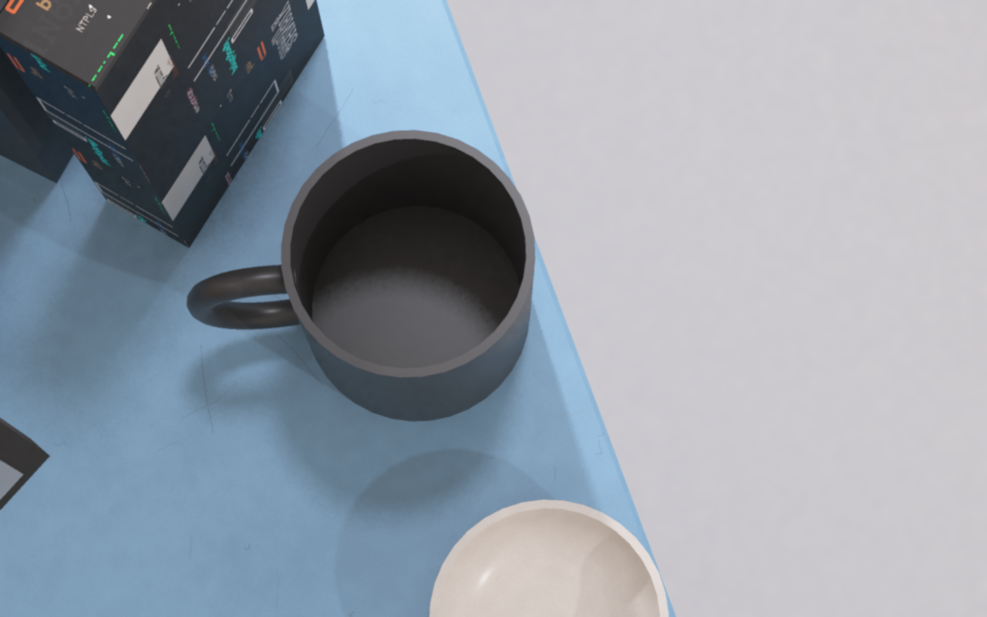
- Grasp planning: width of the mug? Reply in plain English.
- Around 0.096 m, I'd say.
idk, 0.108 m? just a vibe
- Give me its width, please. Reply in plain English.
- Somewhere near 0.096 m.
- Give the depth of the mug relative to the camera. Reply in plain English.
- The mug sits about 0.775 m away.
